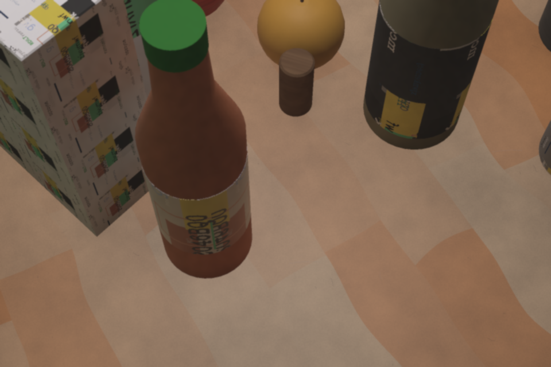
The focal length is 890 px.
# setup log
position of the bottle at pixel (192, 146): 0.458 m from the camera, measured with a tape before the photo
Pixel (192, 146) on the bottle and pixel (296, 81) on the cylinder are 0.175 m apart.
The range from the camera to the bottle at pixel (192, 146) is 0.458 m.
